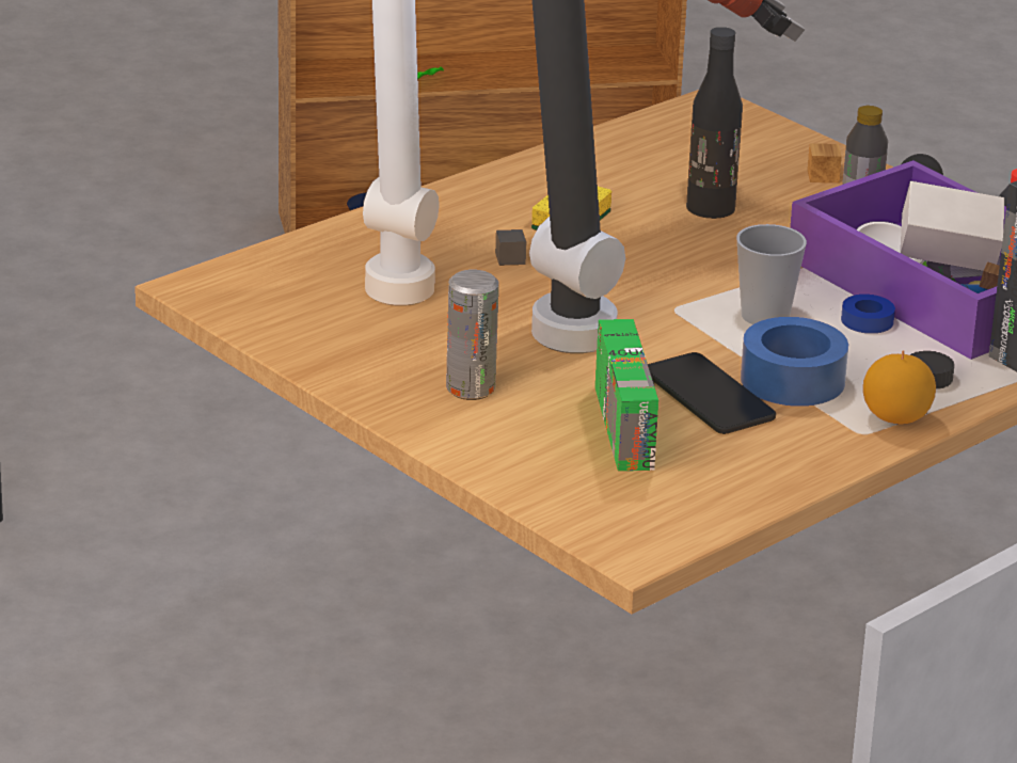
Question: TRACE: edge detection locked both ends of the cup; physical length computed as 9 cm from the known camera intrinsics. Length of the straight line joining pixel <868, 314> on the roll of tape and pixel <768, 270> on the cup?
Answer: Approx. 11 cm

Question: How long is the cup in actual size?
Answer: 9 cm

